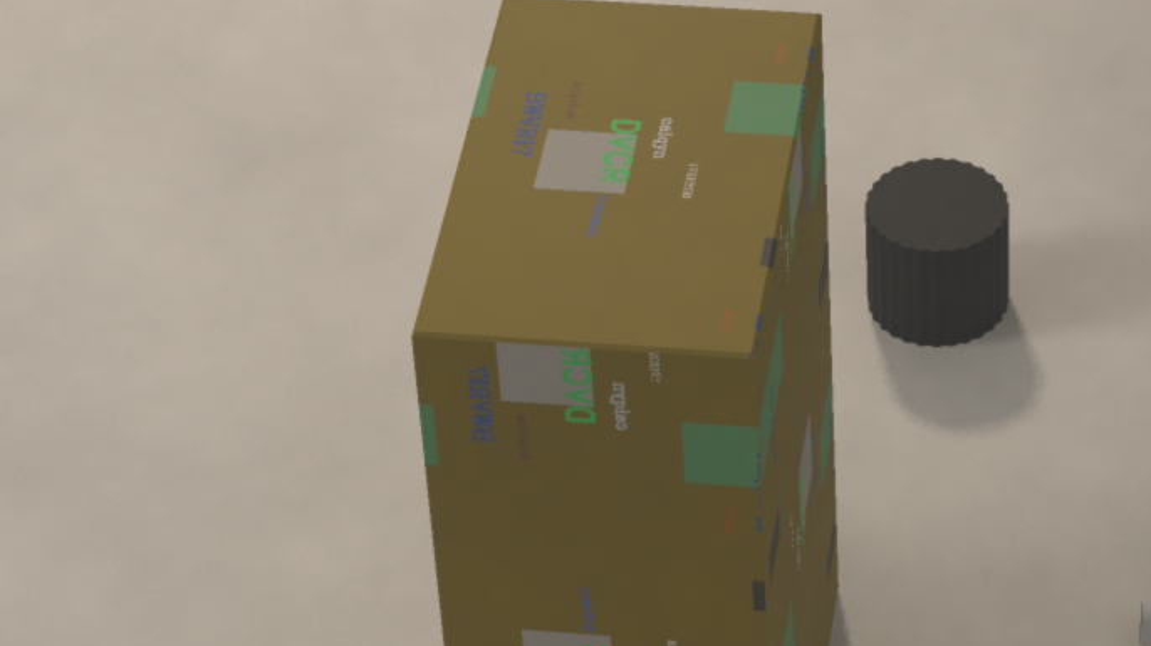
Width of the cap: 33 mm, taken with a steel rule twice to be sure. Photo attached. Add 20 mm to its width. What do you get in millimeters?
It works out to 53 mm.
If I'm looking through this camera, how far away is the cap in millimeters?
The z-distance from the camera to the cap is 1158 mm.
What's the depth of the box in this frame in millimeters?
The camera sees the box at a depth of 943 mm.
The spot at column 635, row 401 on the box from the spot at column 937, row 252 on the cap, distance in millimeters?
Straight-line distance, the spot at column 635, row 401 on the box to the spot at column 937, row 252 on the cap: 225 mm.
